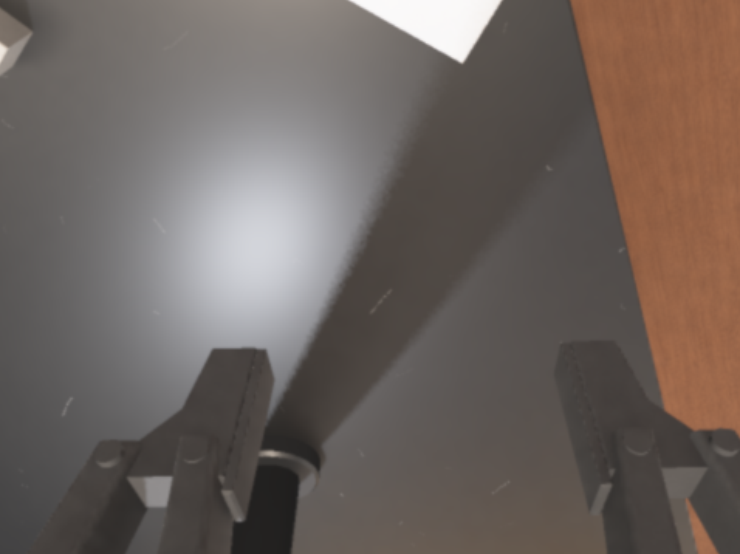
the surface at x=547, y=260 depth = 39.4 centimeters
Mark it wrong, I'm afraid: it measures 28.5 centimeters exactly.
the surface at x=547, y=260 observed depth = 28.5 centimeters
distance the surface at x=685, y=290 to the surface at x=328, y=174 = 117.3 centimeters
